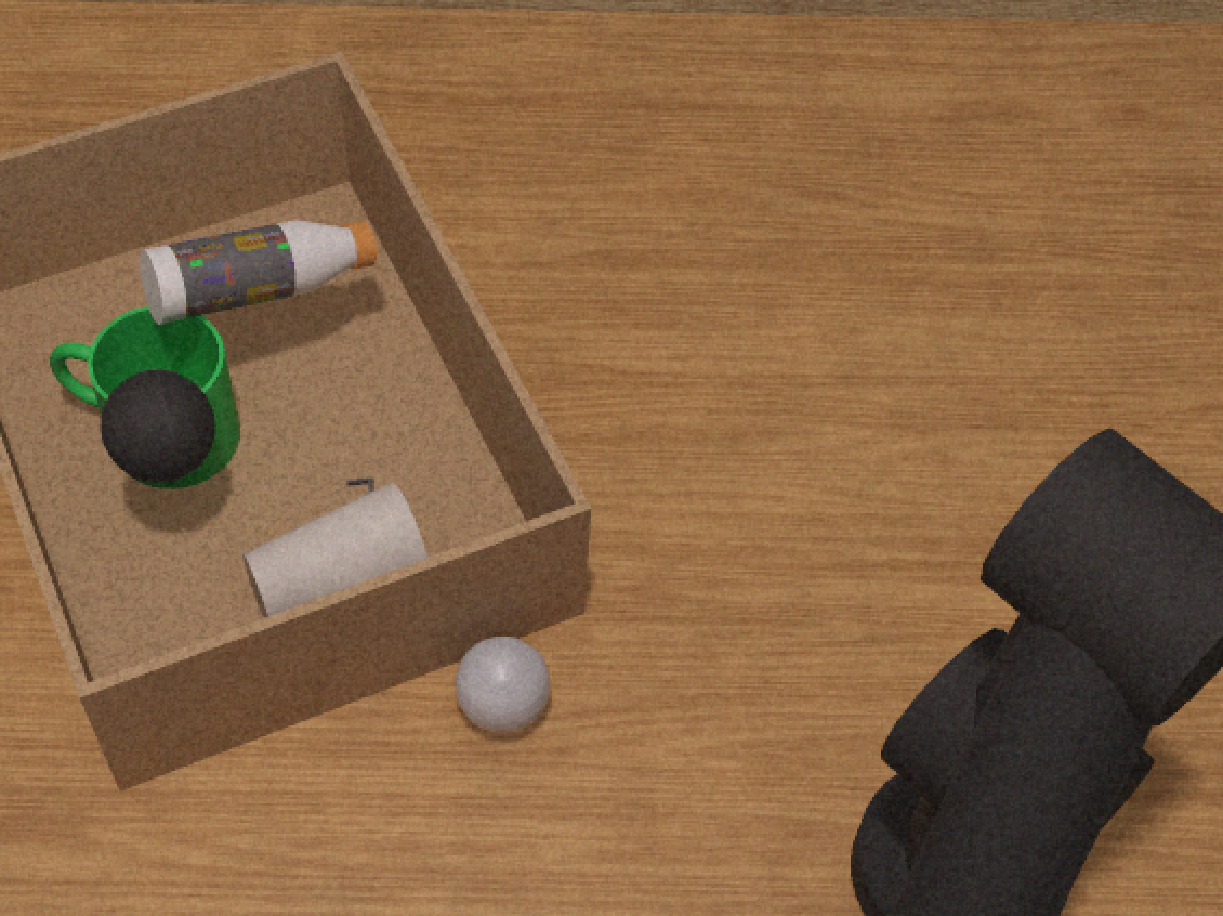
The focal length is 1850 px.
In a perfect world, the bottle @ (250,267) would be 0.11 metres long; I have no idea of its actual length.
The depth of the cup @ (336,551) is 1.1 metres.
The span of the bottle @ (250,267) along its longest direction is 0.15 metres.
